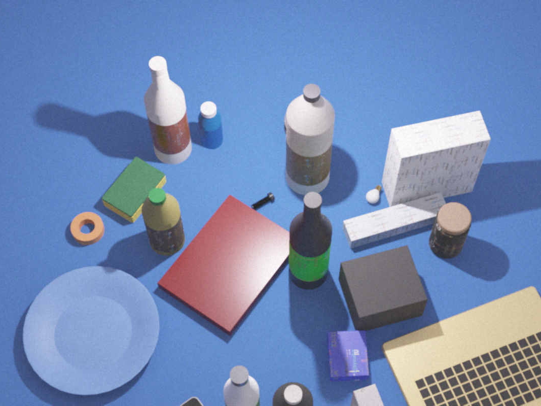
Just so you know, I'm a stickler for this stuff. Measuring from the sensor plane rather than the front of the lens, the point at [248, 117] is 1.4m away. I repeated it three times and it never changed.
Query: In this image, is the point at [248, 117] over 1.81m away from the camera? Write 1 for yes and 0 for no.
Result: 0
